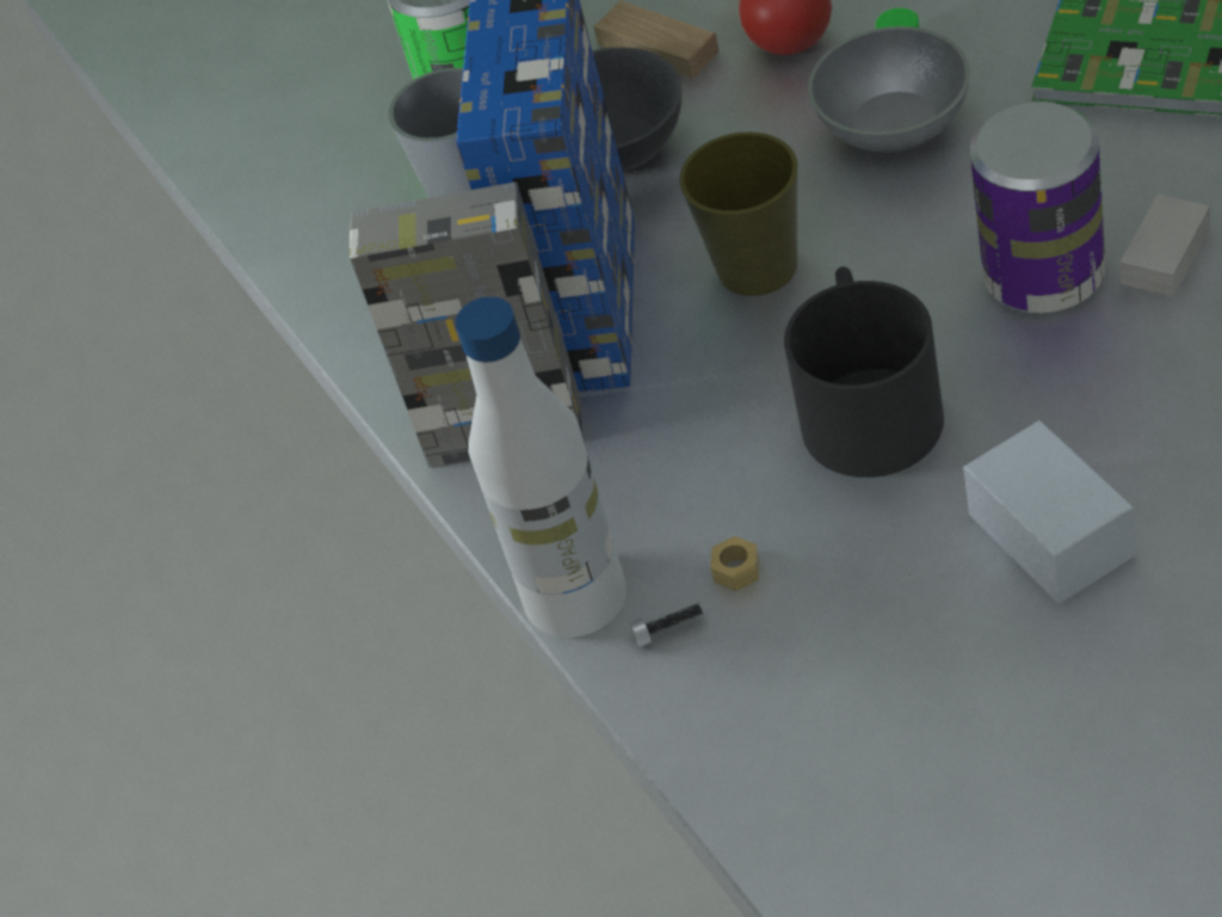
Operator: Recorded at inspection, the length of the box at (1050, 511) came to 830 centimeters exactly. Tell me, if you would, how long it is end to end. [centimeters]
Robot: About 9 centimeters, going by the photo. Is 830 centimeters a typo?
